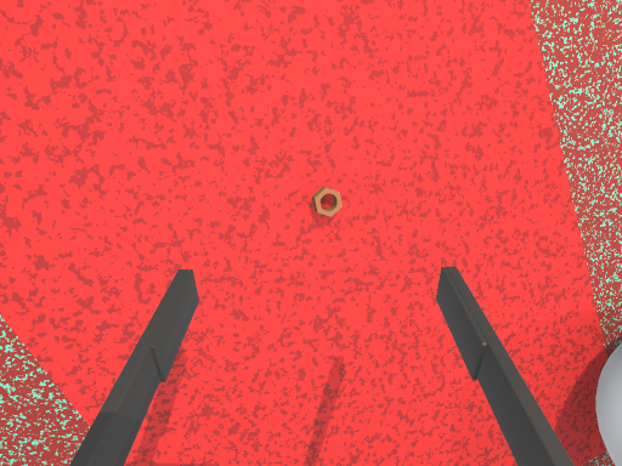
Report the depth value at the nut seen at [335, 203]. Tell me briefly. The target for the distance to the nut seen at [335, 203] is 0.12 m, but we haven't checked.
The camera is separated from the nut seen at [335, 203] by 0.19 m.
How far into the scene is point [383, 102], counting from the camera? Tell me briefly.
The z-distance from the camera to point [383, 102] is 0.19 m.
